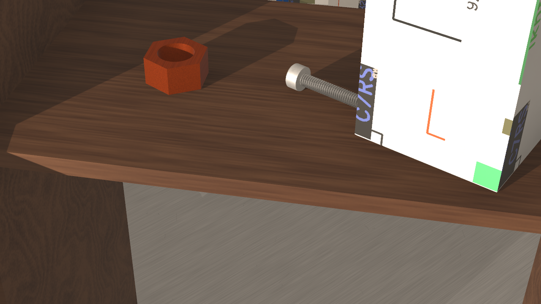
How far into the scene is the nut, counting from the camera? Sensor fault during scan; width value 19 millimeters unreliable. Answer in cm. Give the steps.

Actual size ≈ 2.8 cm
Opposite edges: (144, 68), (208, 63)
Apparent size = √((208 - 144)² + (68 - 63)²) = 64 px
Focal length ≈ 840 px
Distance = focal length × actual size / apparent size = 840 × 2.8 / 64 = 36.8 cm
